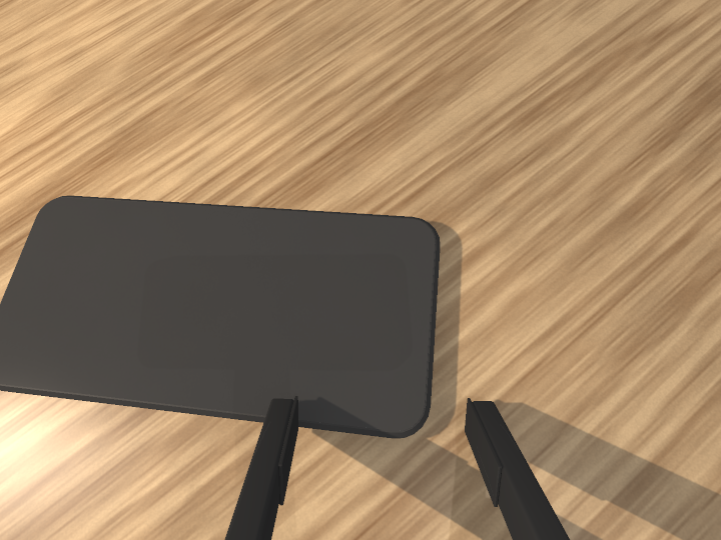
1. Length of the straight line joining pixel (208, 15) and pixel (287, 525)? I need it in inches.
8.9 inches
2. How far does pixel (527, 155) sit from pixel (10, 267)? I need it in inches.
8.2 inches
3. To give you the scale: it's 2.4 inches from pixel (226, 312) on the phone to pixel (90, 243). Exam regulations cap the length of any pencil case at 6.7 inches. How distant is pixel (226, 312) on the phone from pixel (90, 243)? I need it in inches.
2.4 inches
